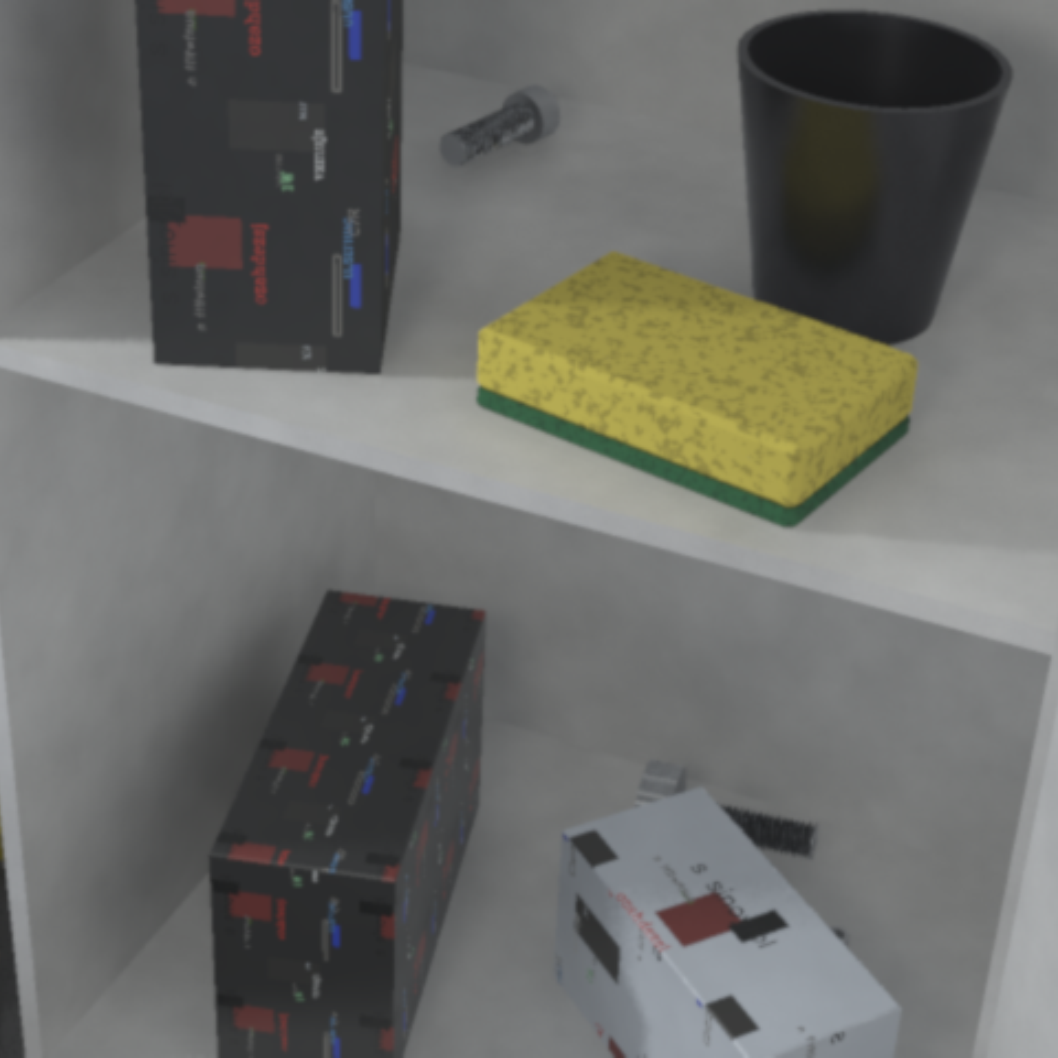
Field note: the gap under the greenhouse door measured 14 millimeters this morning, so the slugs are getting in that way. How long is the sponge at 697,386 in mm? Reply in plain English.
Along its longest axis, the sponge at 697,386 measures 114 millimeters.

